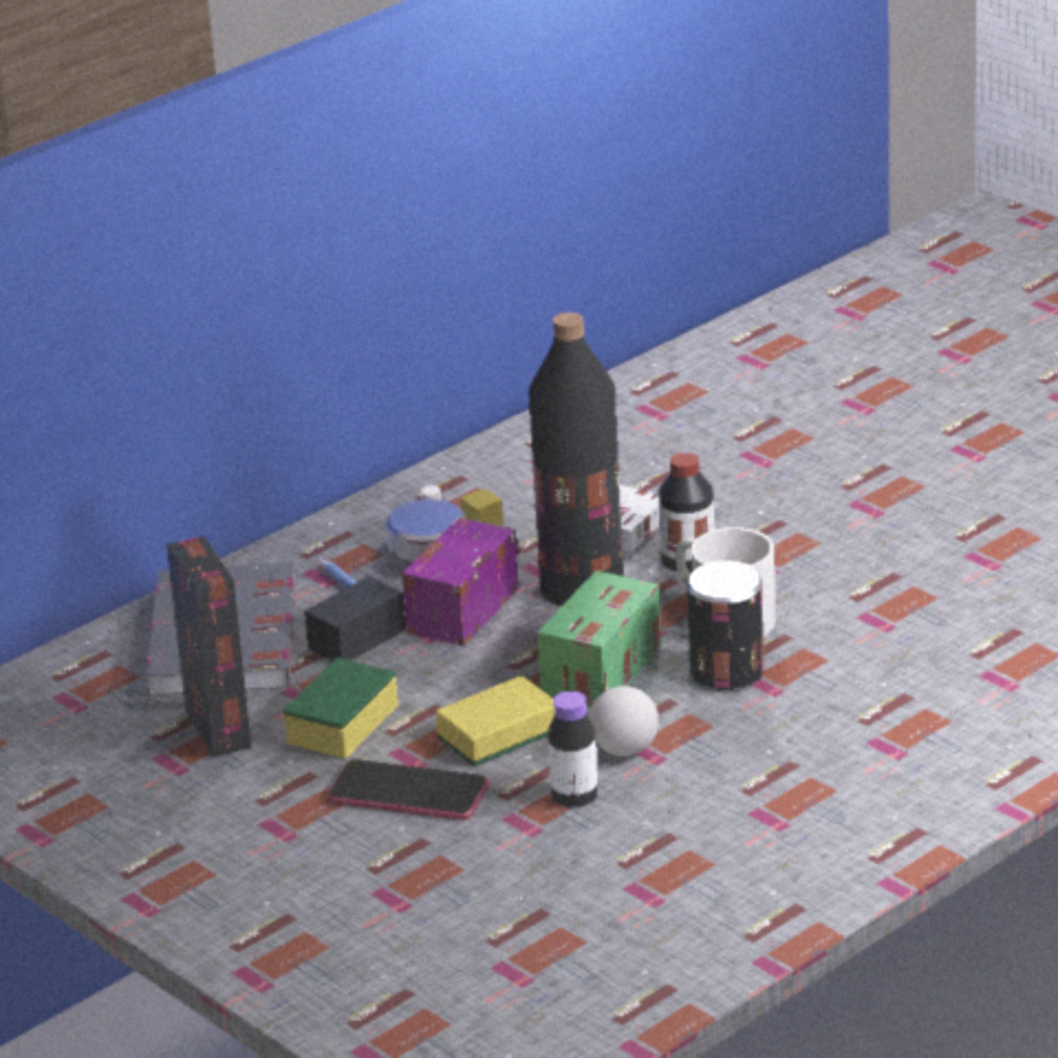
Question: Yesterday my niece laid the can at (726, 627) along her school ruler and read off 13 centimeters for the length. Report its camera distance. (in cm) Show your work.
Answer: Physical size = 13.0 cm, as given
Edge pixels: (726, 563), (726, 691)
Size in the image = 691 - 563 = 128 px
Focal length: about 3690 px
Depth = focal length * physical size / size in the image = 3690 * 13.0 / 128 = 374.8 cm
